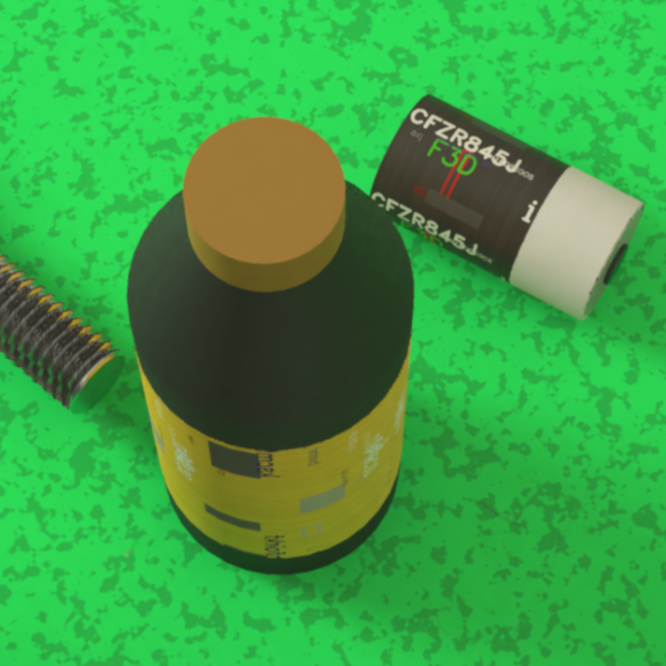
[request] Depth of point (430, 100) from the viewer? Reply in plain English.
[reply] It's roughly 56.7cm from the lens.
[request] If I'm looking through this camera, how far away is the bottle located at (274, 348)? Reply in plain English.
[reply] It's roughly 43.9cm from the lens.
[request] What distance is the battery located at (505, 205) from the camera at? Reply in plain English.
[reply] Approximately 55.4cm.
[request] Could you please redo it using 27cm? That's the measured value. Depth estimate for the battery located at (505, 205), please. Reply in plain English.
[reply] According to the information above, 27cm.
